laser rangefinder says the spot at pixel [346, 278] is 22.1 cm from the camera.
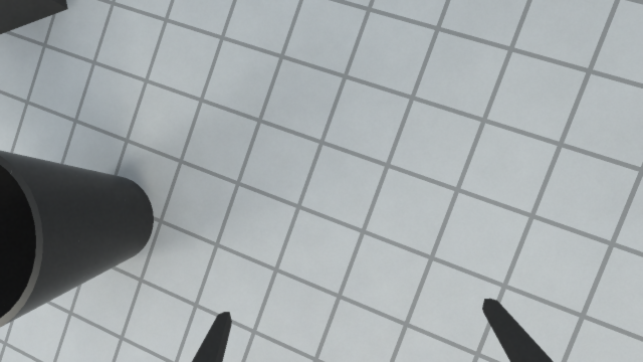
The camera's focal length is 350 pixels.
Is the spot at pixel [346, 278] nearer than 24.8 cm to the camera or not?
yes
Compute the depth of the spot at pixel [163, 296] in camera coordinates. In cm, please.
Depth: 24.2 cm.
